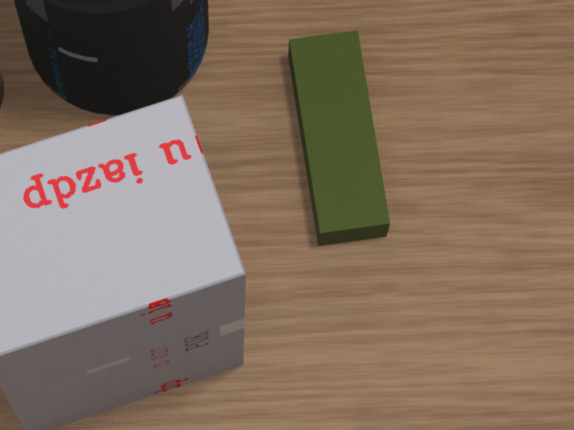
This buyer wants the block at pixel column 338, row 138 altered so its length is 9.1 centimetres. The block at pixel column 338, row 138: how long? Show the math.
Distance ~ 88.6 cm
Opposite edges: (322, 34), (355, 240)
Apparent size = sqrt((355 - 322)**2 + (240 - 34)**2) = 209 px
Focal length ~ 2120 px
Actual size = distance * apparent size / focal length = 88.6 * 209 / 2120 = 8.7 cm
